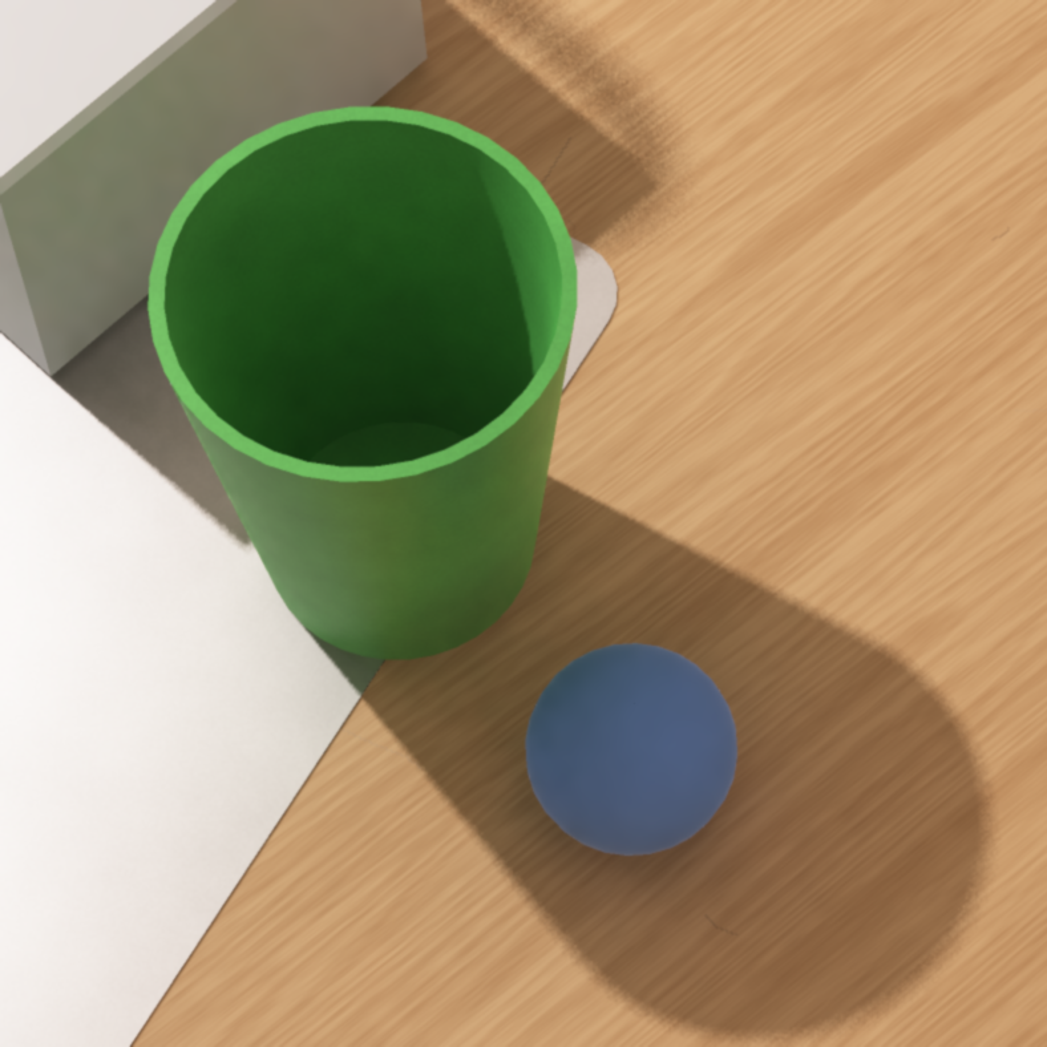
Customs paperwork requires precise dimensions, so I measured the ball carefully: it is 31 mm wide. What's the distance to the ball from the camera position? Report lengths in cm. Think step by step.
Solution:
Actual size ≈ 3.1 cm (your figure)
Opposite edges: (557, 822), (705, 675)
Size in the image = √((705 − 557)² + (822 − 675)²) = 209 px
Focal length ≈ 4440 px
Distance = focal length × actual size / size in the image = 4440 × 3.1 / 209 = 65.9 cm
